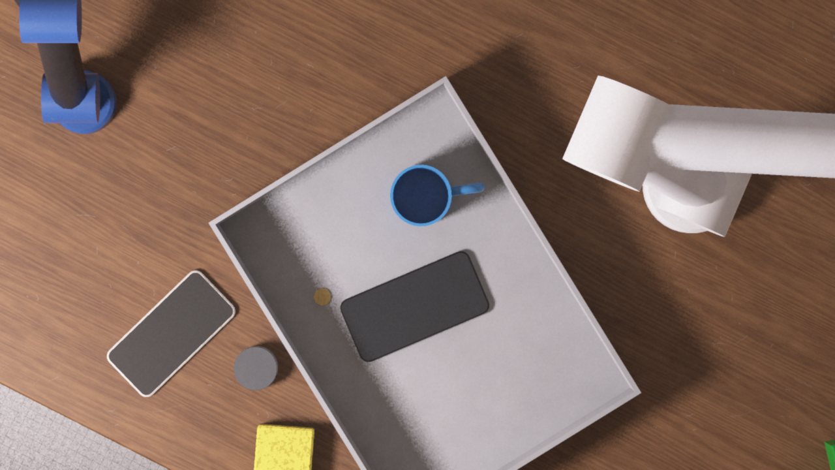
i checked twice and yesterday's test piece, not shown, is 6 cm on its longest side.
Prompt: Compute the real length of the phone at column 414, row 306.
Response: Around 15 cm.

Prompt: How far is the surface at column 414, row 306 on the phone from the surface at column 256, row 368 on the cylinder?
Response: Around 19 cm.

